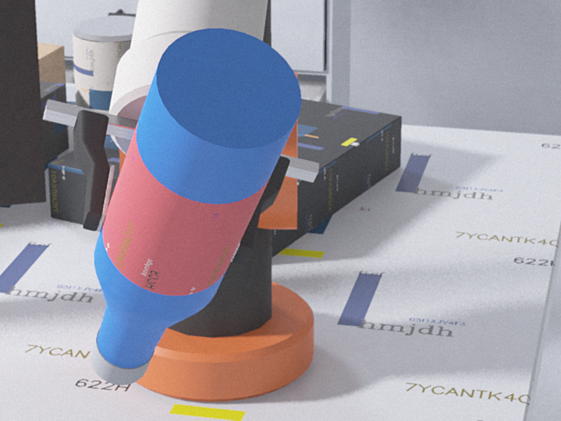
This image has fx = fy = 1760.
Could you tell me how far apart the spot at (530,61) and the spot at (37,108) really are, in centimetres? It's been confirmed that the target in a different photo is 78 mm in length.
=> 316.5 cm
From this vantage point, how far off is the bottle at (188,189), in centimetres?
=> 71.4 cm
